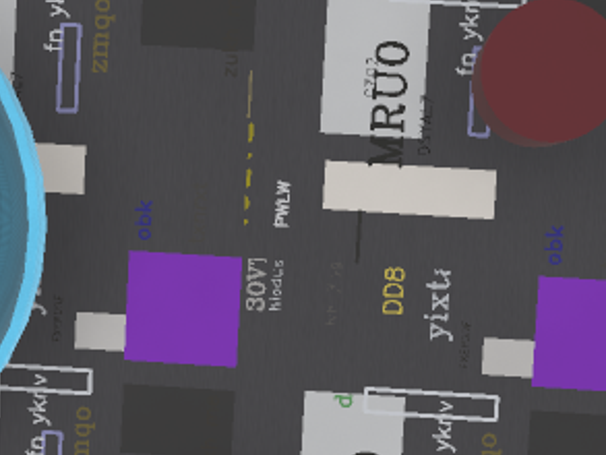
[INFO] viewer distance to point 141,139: 339 mm
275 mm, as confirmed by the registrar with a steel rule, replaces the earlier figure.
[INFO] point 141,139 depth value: 275 mm
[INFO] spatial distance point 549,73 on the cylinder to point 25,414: 182 mm
